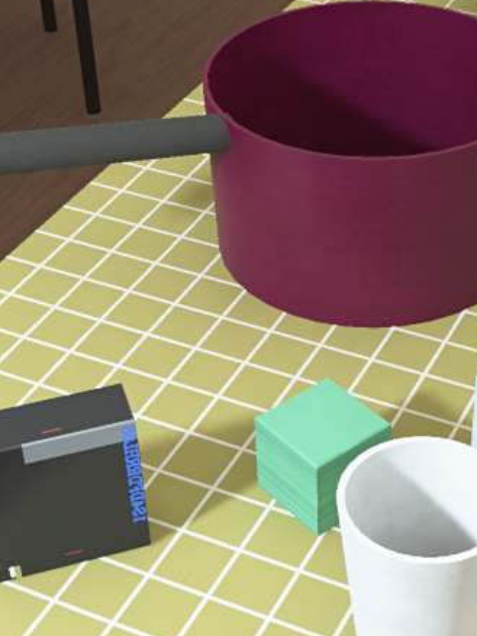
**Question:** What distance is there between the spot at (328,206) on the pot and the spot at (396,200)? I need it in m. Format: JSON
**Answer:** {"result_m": 0.038}

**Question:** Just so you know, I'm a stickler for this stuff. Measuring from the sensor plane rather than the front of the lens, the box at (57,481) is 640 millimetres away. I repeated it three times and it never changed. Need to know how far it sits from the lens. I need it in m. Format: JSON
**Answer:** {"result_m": 0.64}

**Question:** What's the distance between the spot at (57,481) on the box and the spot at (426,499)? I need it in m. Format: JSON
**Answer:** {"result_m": 0.172}

